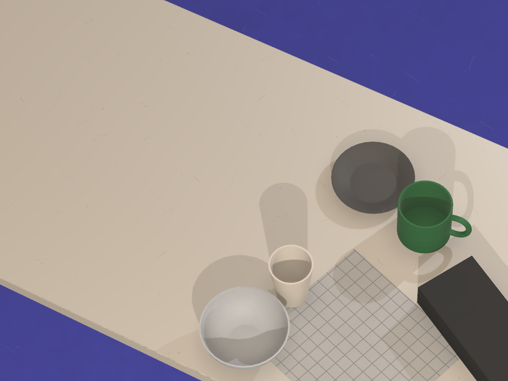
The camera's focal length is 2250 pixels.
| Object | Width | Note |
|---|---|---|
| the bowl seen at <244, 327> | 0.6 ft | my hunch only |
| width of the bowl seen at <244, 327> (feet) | 0.5 |
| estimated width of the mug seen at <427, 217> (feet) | 0.3 |
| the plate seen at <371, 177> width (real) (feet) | 0.4 |
